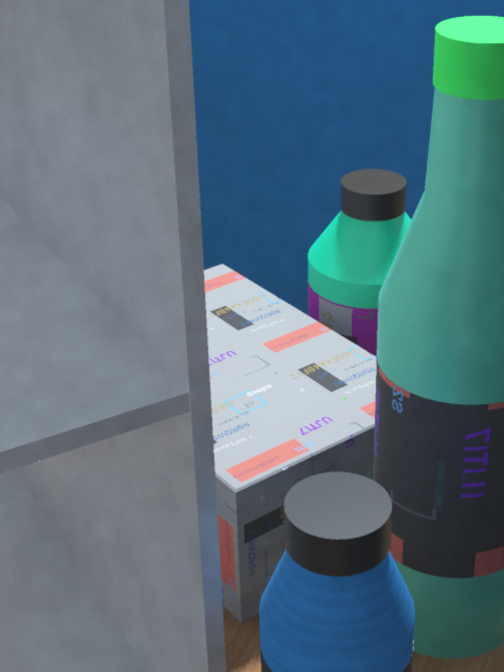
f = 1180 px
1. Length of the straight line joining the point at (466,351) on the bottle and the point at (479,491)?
roughly 5.7 cm
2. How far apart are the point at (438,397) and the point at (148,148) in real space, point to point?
roughly 14.2 cm
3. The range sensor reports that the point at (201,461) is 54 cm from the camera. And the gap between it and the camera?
54 cm
